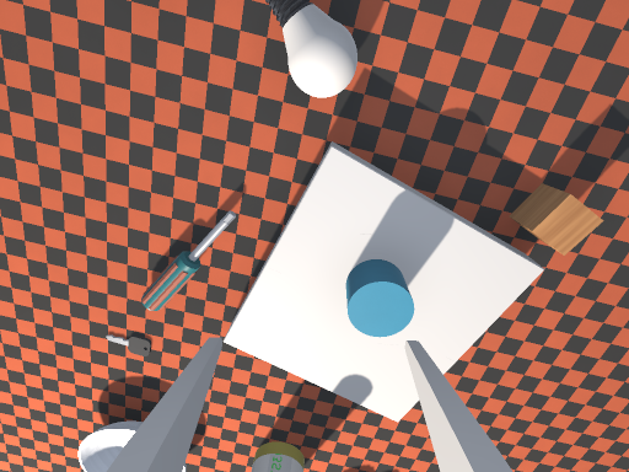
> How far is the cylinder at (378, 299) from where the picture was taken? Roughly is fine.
About 0.24m.
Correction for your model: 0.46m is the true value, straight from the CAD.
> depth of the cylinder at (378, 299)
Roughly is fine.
It's 0.46m away.
